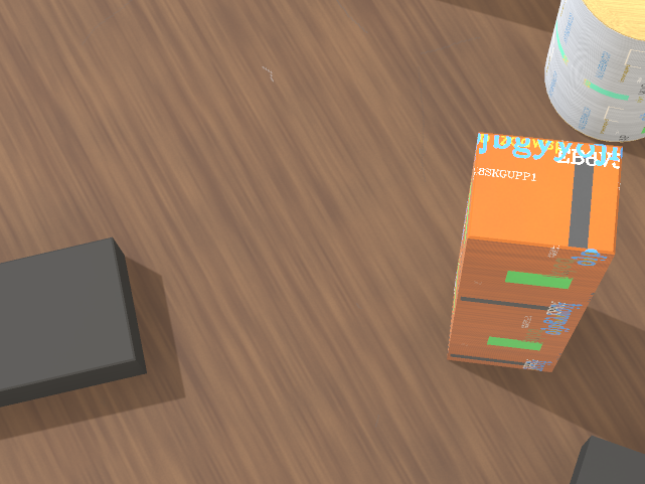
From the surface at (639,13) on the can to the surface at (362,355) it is 19.9 cm.
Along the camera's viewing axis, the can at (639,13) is 56.4 cm out.
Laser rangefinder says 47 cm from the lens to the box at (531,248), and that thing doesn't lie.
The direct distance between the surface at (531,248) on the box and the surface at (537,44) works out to 25.2 cm.
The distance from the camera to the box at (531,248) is 47 cm.
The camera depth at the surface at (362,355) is 66.1 cm.
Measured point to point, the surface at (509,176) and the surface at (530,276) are 4.6 cm apart.
